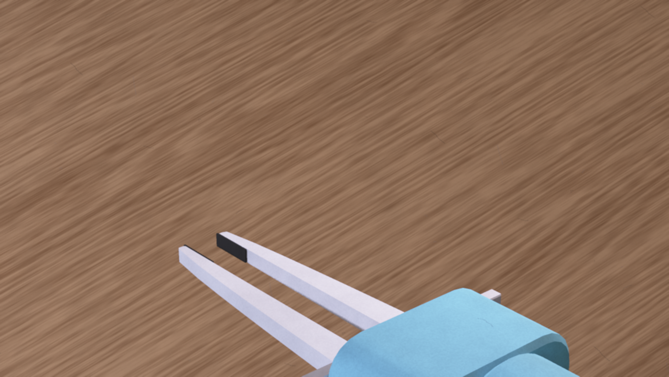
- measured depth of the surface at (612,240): 165.9 cm
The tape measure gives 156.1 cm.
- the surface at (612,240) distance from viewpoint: 156.1 cm
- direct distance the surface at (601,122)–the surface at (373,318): 121.2 cm
